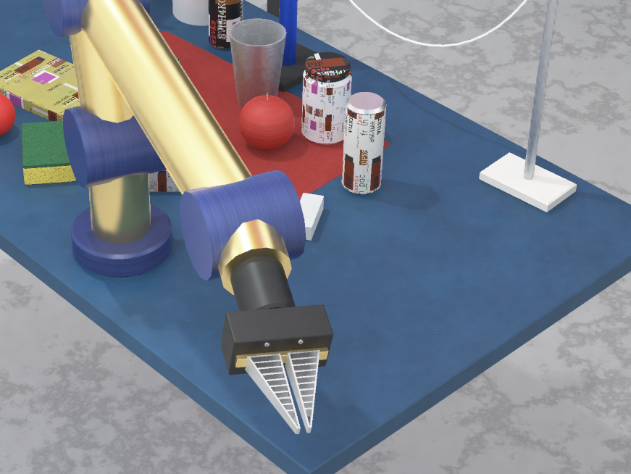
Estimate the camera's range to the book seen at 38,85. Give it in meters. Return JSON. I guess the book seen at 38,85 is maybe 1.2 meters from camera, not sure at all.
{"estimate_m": 2.19}
